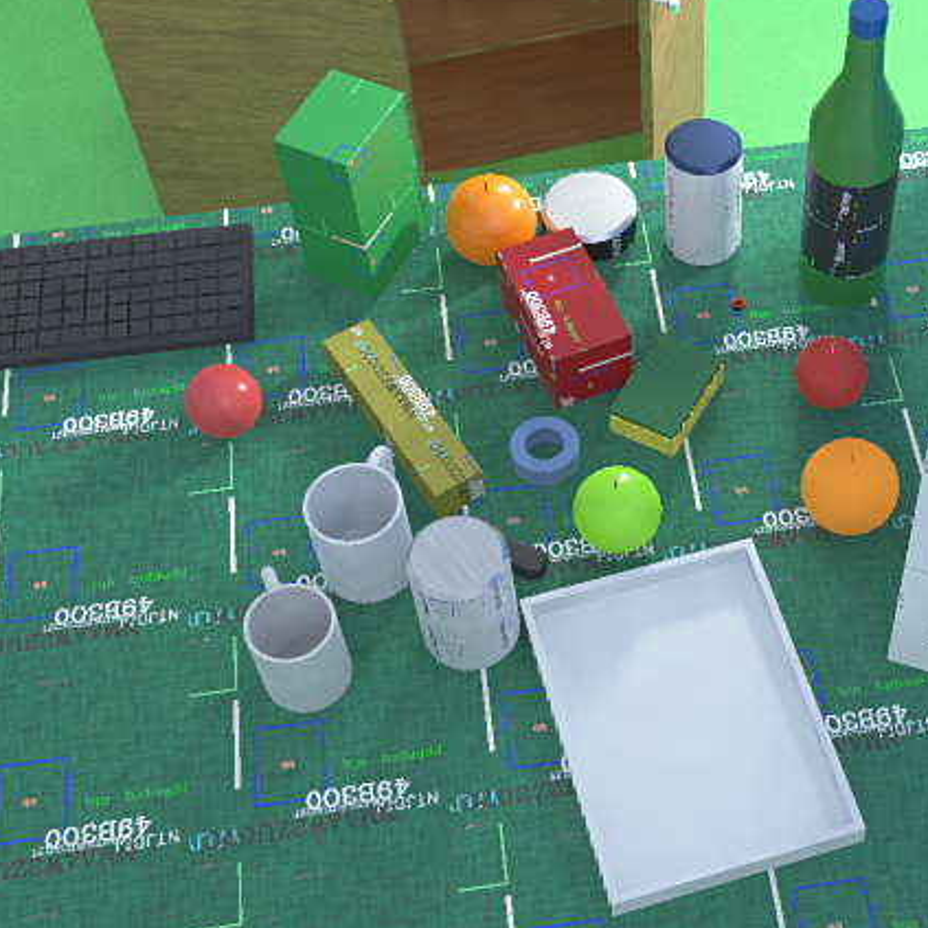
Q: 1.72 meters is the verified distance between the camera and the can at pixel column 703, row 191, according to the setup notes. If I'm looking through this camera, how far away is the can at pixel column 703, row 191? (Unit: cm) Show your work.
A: Depth ≈ 172.0 cm (your figure)
There's nothing to calculate: the depth is 172.0 cm.
